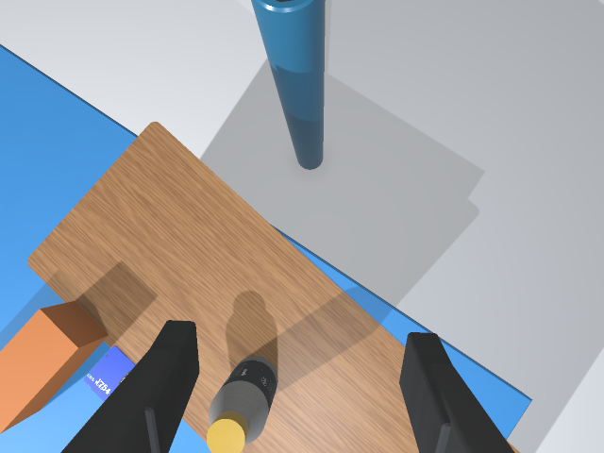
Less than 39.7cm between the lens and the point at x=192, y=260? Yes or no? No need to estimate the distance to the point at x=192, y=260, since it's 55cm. No.
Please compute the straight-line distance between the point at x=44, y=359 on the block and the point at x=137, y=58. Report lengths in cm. Approx. 164.9cm.
